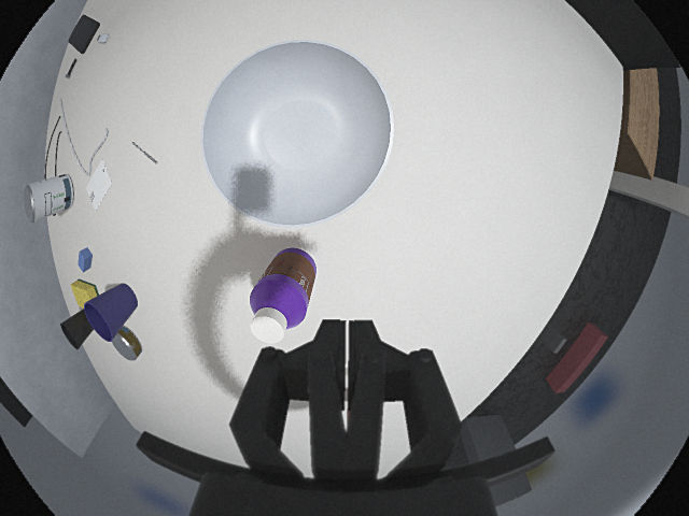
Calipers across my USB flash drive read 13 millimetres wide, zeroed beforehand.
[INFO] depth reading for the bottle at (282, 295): 207 millimetres
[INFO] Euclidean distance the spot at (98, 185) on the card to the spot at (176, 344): 334 millimetres
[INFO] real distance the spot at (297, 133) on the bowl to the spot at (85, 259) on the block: 485 millimetres
